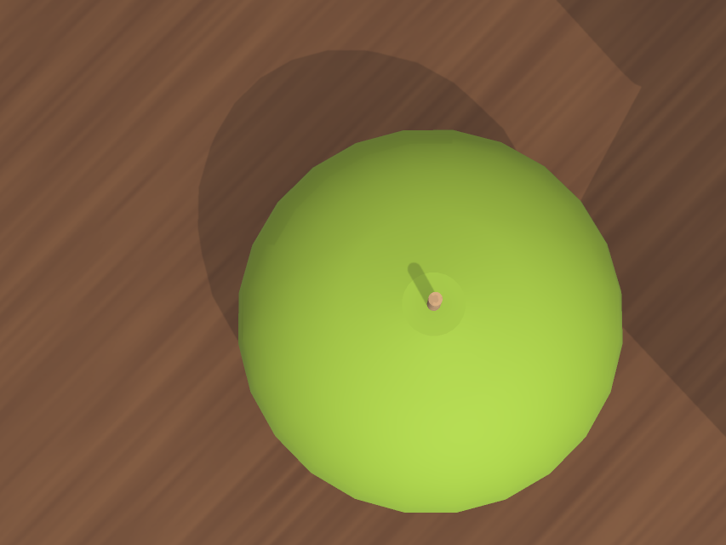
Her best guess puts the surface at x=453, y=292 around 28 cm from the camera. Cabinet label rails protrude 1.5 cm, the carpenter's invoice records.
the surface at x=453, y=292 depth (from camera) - 21.8 cm.
